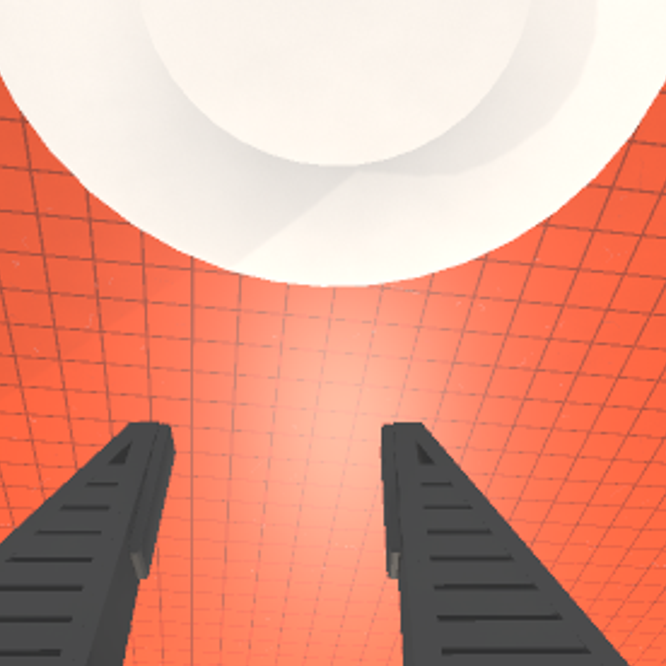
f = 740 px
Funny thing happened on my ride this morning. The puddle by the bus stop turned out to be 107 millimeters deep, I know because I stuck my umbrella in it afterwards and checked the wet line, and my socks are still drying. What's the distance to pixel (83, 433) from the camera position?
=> ~326 millimeters
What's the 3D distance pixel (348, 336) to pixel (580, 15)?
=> ~142 millimeters
